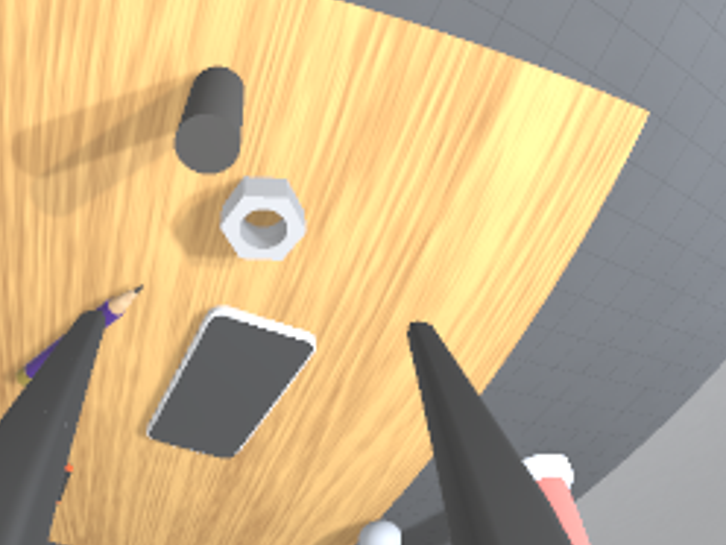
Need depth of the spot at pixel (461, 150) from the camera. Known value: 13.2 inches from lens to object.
13.2 inches.
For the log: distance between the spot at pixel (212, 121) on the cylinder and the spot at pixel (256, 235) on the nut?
4.6 inches.
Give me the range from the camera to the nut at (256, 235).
13.3 inches.
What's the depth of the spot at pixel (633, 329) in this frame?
18.9 inches.
